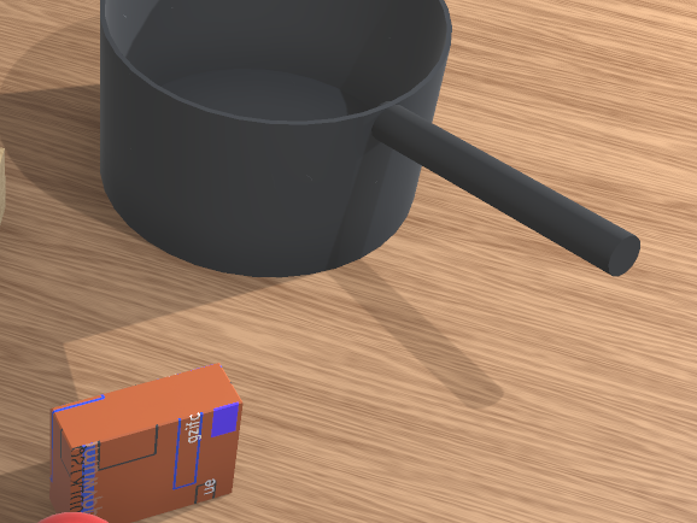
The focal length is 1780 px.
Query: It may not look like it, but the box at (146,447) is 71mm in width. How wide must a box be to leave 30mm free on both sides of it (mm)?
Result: 131mm
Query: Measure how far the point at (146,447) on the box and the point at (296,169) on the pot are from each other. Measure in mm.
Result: 145mm
